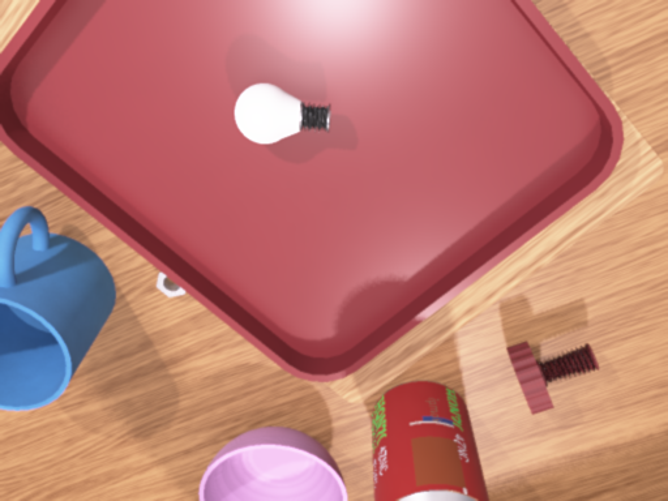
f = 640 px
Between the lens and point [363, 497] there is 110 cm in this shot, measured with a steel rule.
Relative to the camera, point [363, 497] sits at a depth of 110 cm.
